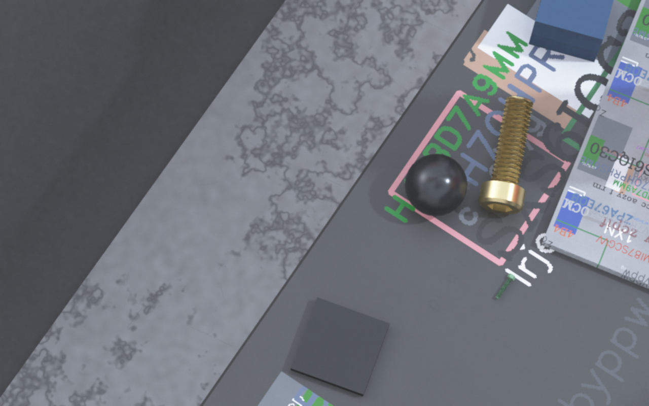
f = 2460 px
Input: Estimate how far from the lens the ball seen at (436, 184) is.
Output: approx. 1.66 metres
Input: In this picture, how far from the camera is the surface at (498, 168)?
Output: approx. 1.69 metres
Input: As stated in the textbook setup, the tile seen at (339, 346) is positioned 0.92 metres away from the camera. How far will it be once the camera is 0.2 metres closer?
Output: 0.72 metres
